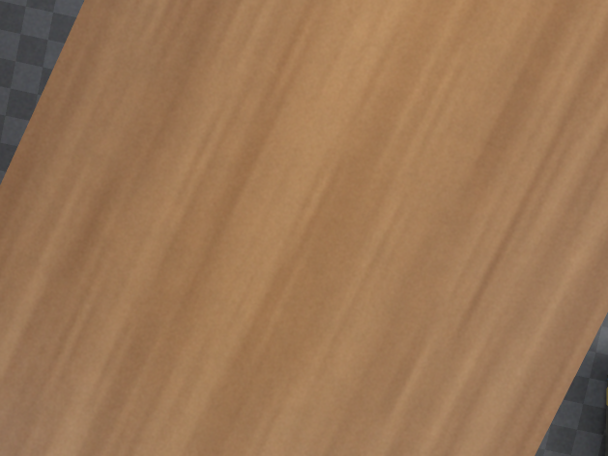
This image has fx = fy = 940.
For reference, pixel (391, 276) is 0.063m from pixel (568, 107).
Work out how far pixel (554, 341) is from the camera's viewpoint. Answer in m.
0.246m
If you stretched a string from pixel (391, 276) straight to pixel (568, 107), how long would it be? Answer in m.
0.063m
